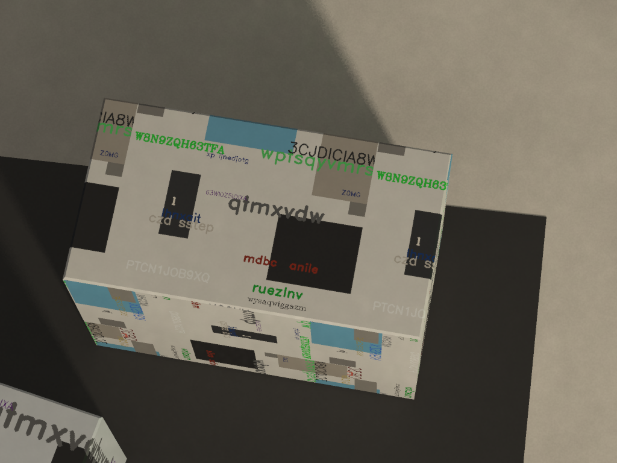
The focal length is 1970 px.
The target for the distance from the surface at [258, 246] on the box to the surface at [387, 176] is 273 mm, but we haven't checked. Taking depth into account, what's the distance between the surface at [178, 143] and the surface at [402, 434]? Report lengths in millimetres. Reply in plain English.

In the real scene, the surface at [178, 143] and the surface at [402, 434] are separated by 143 mm, point to point.

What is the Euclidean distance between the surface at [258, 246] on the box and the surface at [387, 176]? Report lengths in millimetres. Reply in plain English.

The segment joining the surface at [258, 246] on the box and the surface at [387, 176] has a length of 49 mm.

